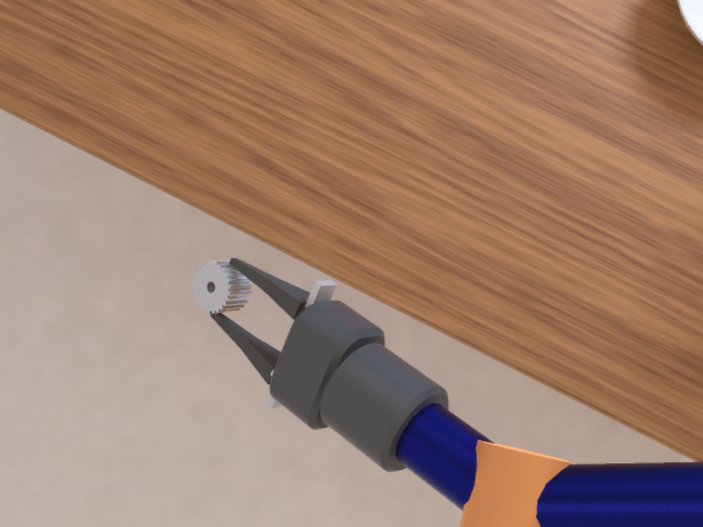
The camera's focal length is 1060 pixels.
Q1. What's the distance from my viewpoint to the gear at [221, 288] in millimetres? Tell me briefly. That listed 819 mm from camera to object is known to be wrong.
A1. Roughly 695 mm from the viewpoint.

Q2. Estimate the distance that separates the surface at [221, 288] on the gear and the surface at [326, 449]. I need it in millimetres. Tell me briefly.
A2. Looks like 907 mm.

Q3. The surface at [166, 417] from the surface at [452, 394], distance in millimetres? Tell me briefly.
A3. 424 mm

